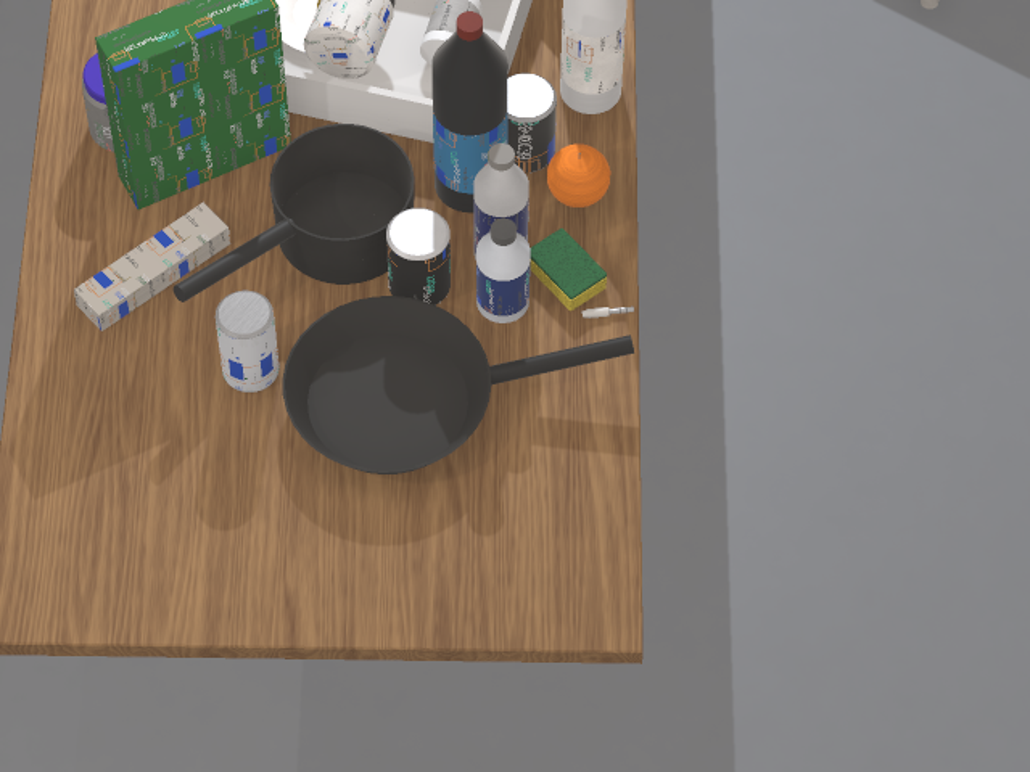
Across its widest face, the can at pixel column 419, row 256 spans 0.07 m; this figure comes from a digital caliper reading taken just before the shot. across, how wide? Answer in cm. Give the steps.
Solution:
Physical size = 7.0 cm (your figure)
Answer: 7.0 cm
